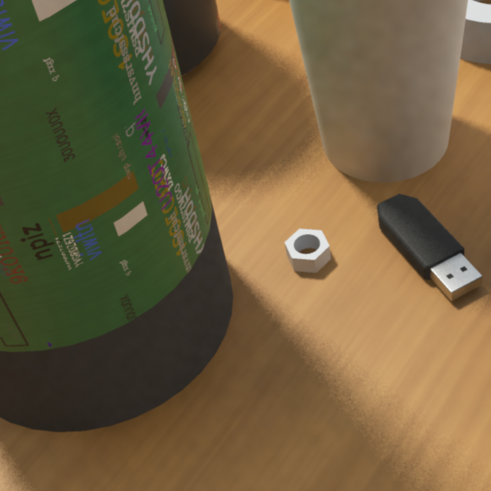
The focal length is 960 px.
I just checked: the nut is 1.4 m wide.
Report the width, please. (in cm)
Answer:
About 1.4 cm, going by the photo. Is 1.4 m a typo?
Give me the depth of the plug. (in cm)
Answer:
30.7 cm
